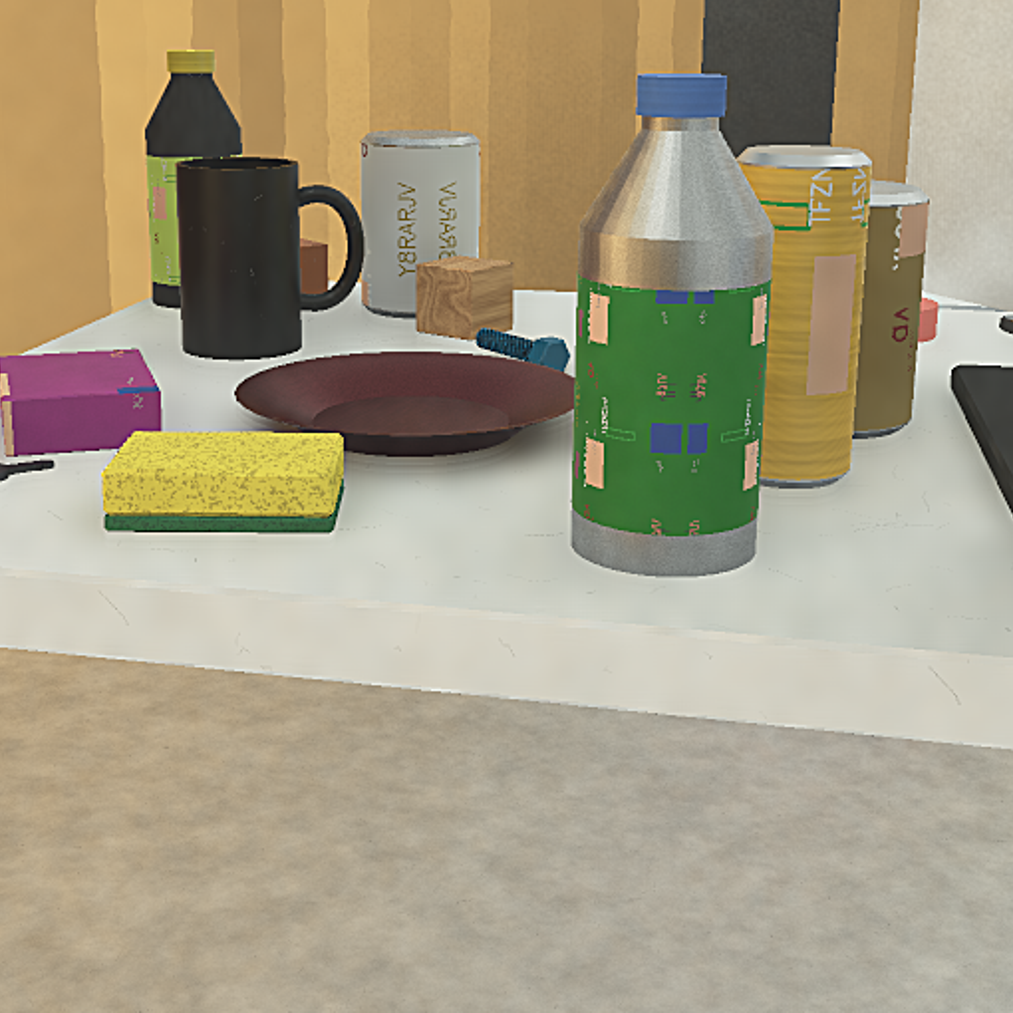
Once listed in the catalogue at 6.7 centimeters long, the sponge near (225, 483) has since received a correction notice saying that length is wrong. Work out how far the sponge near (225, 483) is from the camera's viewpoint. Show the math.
Physical size ≈ 8.8 cm
Edge pixels: (102, 481), (342, 483)
Size in the image = sqrt((342 - 102)^2 + (483 - 481)^2) = 240 px
Focal length ≈ 1590 px
Depth = focal length * physical size / size in the image = 1590 * 8.8 / 240 = 58.3 cm
